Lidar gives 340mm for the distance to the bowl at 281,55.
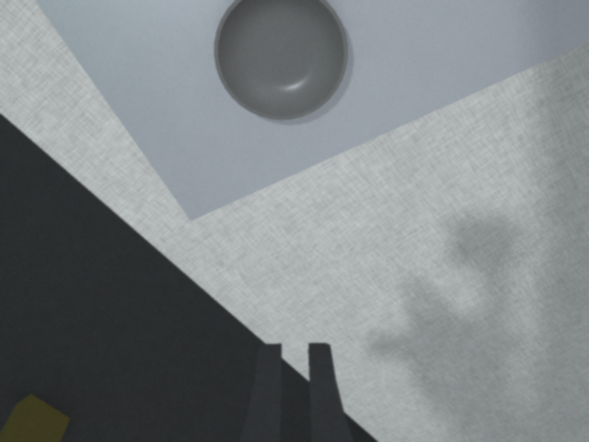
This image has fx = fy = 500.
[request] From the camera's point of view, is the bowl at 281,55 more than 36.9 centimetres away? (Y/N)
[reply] N
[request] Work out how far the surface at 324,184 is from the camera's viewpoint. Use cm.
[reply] about 39.5 centimetres
